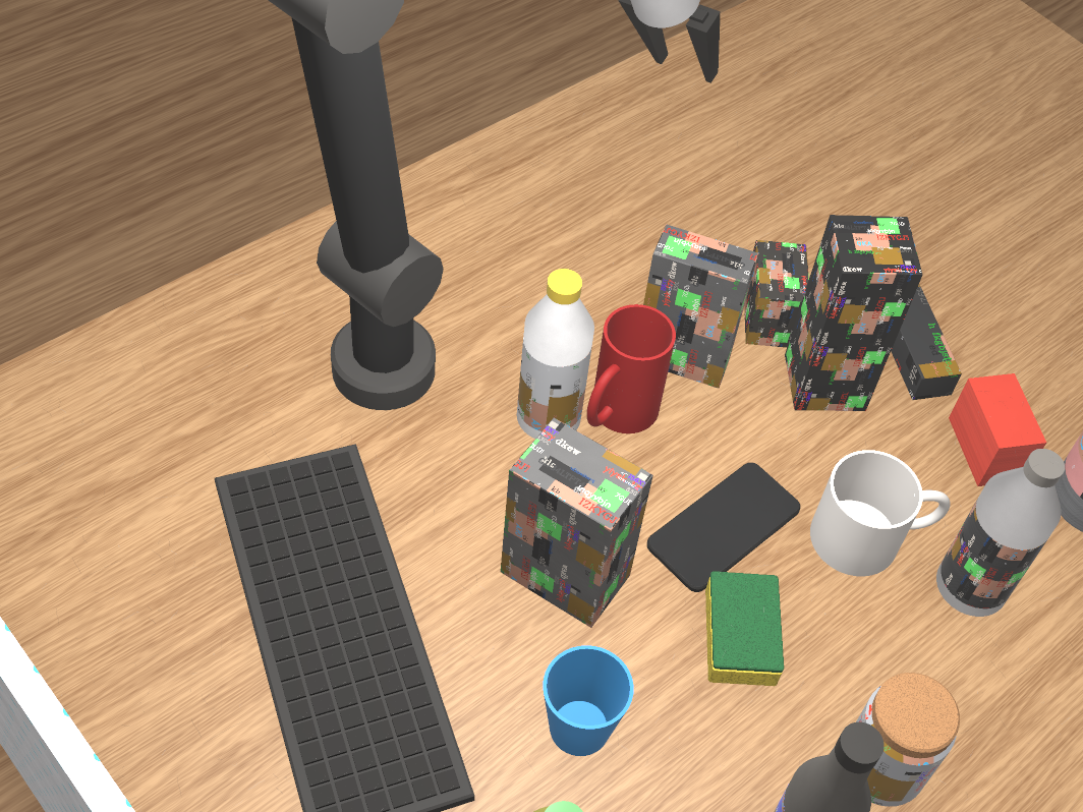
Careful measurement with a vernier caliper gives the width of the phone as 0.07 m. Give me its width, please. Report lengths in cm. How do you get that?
Real size: about 7.0 cm (given)
So the width is 7.0 cm.
